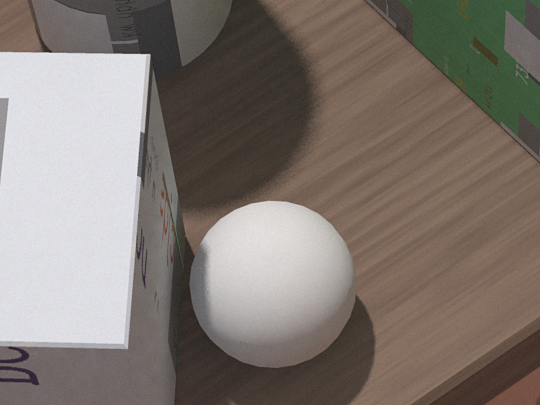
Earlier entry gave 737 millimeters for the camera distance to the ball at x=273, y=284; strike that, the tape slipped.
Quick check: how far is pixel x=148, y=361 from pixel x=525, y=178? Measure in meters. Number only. 0.126
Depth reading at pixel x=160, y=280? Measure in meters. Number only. 0.618
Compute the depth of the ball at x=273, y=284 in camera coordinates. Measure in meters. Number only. 0.624
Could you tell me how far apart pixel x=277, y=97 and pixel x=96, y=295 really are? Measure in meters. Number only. 0.139
